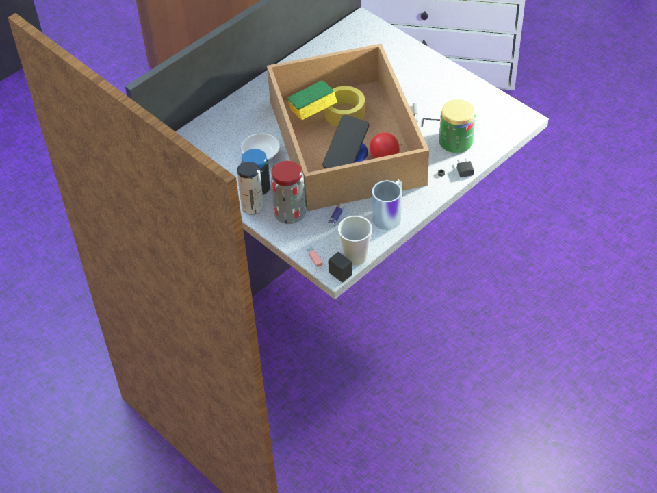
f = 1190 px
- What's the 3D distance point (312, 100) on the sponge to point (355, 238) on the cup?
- 0.41m or so.
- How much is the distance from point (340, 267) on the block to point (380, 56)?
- It comes to 0.66m.
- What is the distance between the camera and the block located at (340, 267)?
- It's about 2.65m away.
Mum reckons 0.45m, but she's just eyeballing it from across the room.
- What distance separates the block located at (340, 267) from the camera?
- Around 2.65m.
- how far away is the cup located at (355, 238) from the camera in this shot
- Around 2.73m.
